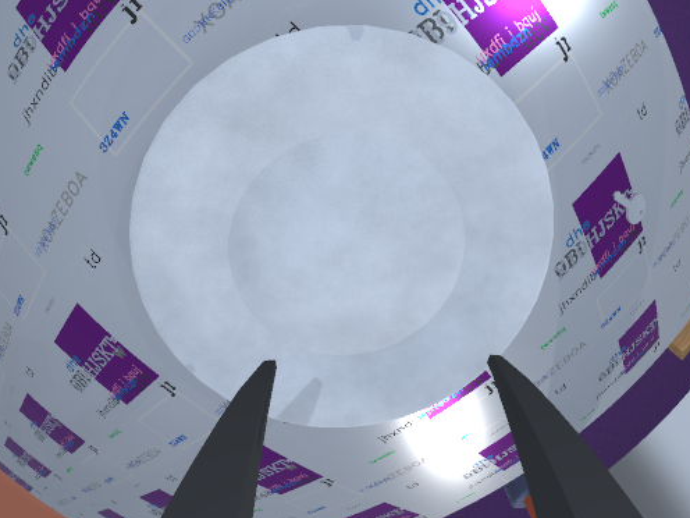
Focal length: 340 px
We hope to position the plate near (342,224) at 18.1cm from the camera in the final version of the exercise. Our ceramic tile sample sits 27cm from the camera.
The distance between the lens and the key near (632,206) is 20cm.
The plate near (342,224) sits 18.2cm from the camera.
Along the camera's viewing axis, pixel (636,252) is 22.1cm out.
